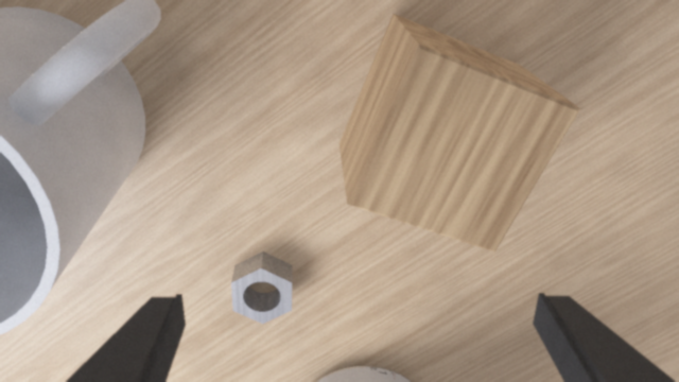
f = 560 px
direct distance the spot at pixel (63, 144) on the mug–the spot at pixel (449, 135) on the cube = 10.9 centimeters
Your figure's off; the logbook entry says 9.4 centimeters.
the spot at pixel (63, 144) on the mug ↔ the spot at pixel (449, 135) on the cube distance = 9.4 centimeters
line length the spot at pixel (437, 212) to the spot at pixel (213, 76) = 8.5 centimeters
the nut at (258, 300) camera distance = 21.6 centimeters
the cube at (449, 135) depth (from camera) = 14.5 centimeters
